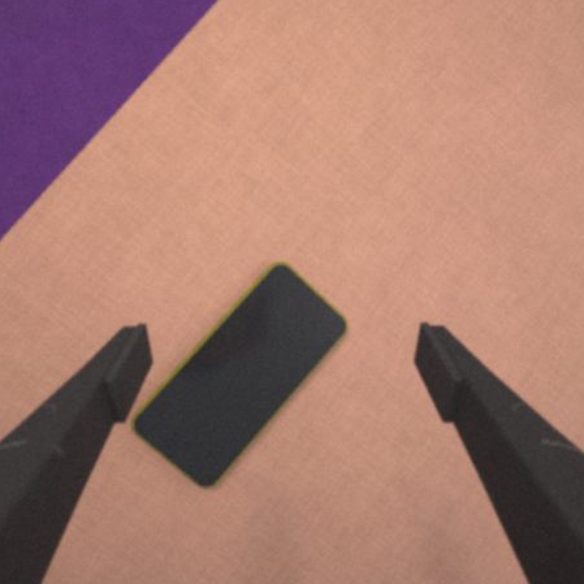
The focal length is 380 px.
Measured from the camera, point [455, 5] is 11 inches away.
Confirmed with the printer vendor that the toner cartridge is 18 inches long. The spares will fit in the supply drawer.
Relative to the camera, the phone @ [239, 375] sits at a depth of 10 inches.
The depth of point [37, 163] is 30 inches.
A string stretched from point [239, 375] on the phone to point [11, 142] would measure 33 inches.
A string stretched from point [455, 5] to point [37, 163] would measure 33 inches.
